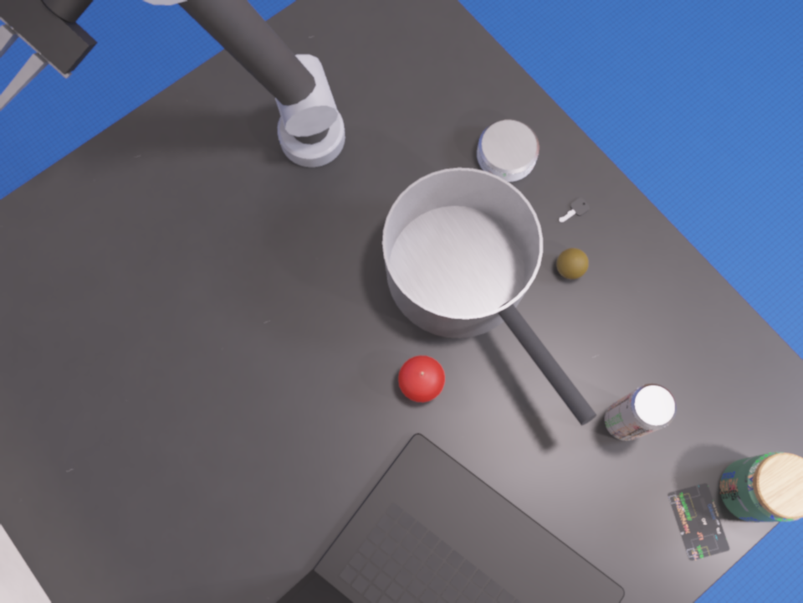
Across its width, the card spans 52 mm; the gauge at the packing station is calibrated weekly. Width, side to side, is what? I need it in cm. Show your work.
Actual size = 5.2 cm (given)
So the width is 5.2 cm.
